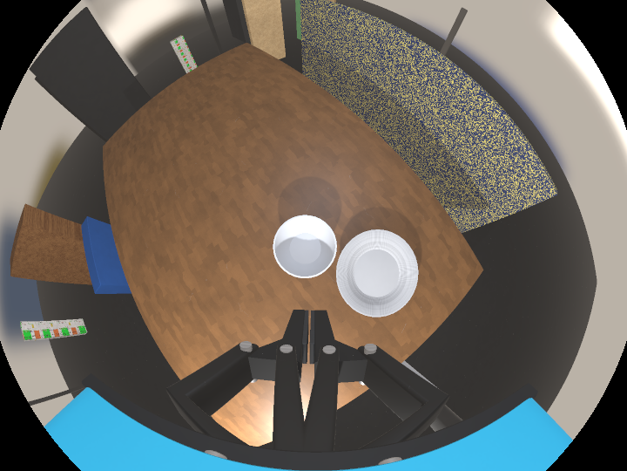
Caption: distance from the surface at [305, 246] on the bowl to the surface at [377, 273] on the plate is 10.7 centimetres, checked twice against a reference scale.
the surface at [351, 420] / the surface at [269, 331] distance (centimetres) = 99.8
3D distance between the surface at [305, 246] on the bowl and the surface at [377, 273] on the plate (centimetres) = 10.7
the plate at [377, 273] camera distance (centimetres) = 27.3
